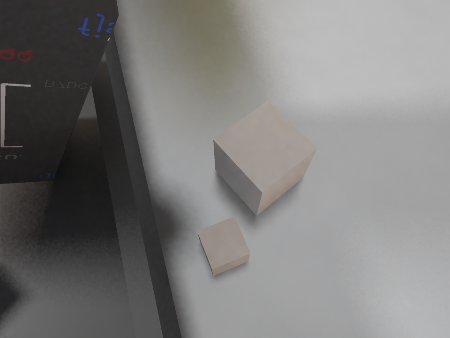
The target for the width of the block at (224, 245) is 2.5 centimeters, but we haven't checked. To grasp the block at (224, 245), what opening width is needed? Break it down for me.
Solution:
Distance ≈ 23.4 cm
Endpoints: (205, 253), (243, 238)
Size in pixels = √((243 − 205)² + (253 − 238)²) = 41 px
Focal length ≈ 370 px
True size = distance × size in pixels ÷ focal length = 23.4 × 41 ÷ 370 = 2.6 cm
